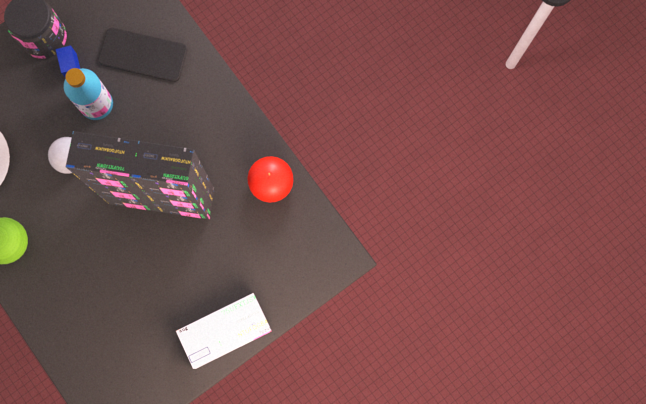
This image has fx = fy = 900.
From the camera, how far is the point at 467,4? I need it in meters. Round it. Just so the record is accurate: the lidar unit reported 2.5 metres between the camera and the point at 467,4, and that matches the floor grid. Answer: 2.5
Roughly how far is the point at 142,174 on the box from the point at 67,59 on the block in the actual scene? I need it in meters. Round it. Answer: 0.4
